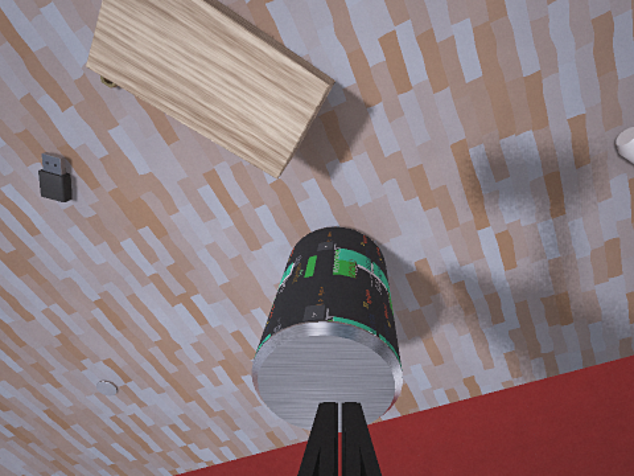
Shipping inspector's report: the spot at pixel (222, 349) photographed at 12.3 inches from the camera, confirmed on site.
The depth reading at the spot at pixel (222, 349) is 12.3 inches.
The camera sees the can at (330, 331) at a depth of 6 inches.
